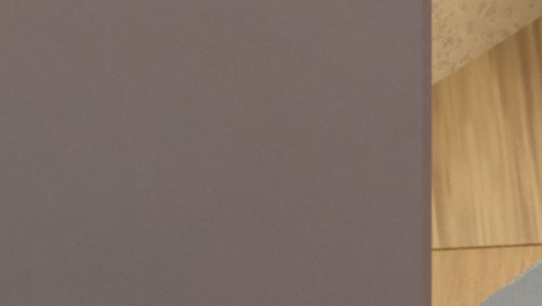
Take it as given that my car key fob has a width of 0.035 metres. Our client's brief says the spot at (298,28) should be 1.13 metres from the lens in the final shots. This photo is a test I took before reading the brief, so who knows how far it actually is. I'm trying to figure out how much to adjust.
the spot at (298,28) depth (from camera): 1.47 metres.
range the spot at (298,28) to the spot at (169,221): 0.1 metres.
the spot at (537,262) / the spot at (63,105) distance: 0.38 metres.
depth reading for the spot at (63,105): 1.53 metres.
